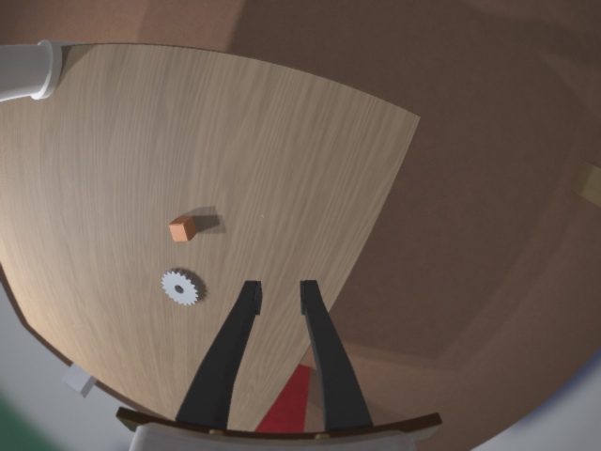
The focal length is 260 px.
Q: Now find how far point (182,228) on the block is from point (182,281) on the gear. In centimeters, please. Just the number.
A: 8.8
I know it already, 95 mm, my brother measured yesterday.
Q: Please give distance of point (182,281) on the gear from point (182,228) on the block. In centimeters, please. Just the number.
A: 9.5
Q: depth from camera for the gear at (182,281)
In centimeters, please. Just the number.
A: 32.6
